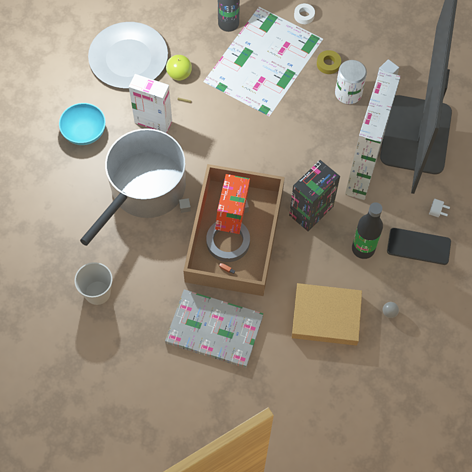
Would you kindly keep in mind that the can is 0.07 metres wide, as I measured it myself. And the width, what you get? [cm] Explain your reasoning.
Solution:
Physical size = 7.0 cm (from the question)
No estimate is needed, so the answer is 7.0 cm.
